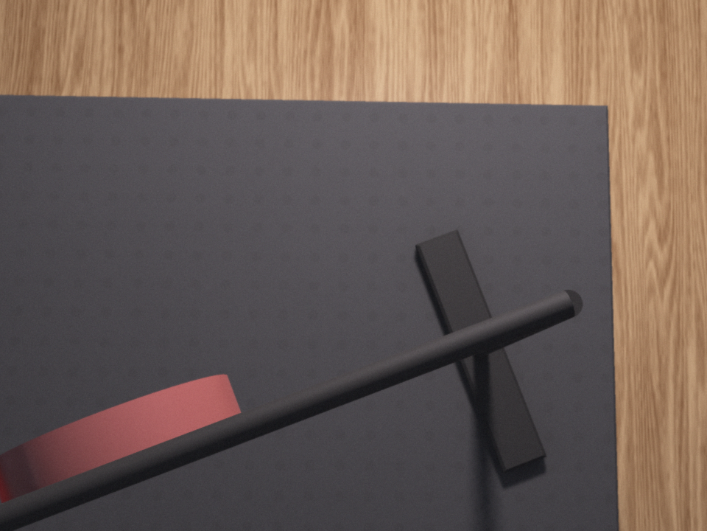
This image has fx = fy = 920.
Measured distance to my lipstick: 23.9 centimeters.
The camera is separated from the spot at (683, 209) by 125.2 centimeters.
